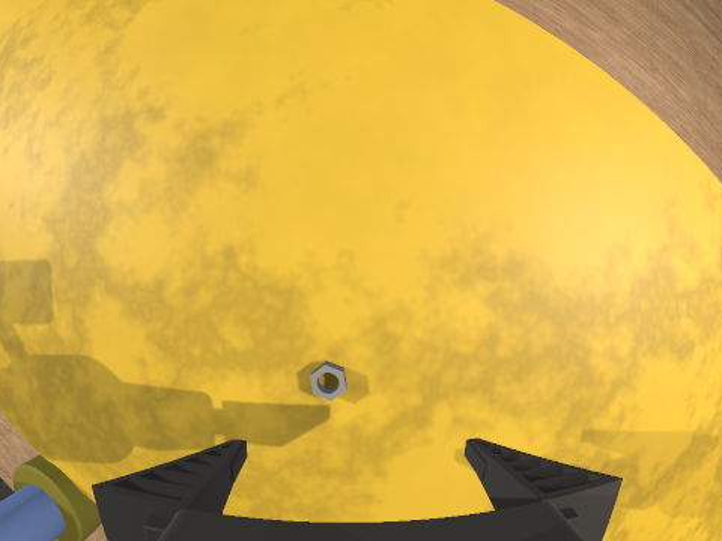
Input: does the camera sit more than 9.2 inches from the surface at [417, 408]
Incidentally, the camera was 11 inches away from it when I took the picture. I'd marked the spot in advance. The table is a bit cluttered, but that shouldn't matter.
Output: yes
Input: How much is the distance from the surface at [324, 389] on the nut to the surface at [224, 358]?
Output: The straight-line distance between the surface at [324, 389] on the nut and the surface at [224, 358] is 3.3 inches.
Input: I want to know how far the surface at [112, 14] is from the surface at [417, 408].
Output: The surface at [112, 14] and the surface at [417, 408] are 19.4 inches apart.
